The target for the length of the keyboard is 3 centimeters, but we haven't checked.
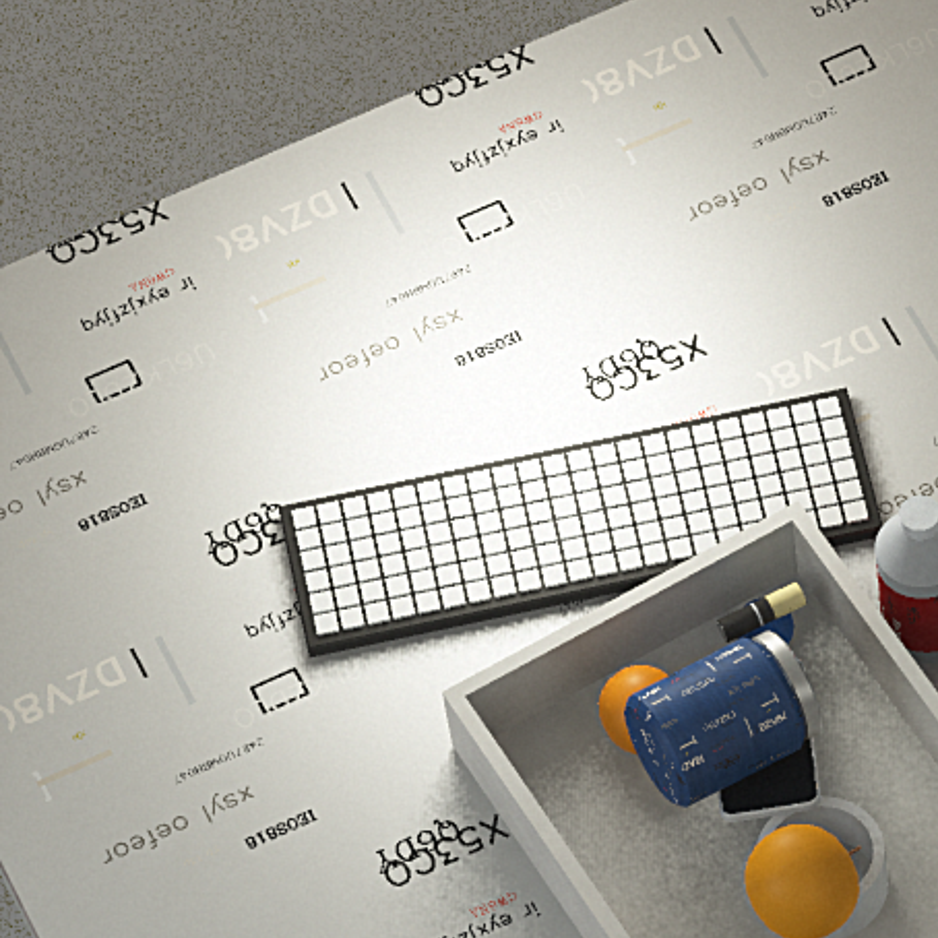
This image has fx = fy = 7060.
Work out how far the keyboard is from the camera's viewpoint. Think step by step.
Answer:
Physical size ≈ 43.3 cm
Edges: (293, 582), (865, 461)
Apparent size = √((865 - 293)² + (582 - 461)²) = 585 px
Distance = focal length × physical size / apparent size = 7060 × 43.3 / 585 = 522.6 cm
